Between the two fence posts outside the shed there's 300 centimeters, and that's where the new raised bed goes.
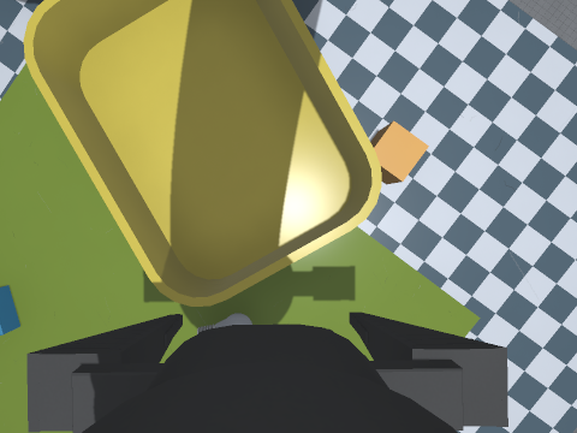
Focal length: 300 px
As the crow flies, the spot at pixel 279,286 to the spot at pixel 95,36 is 22.6 centimeters.
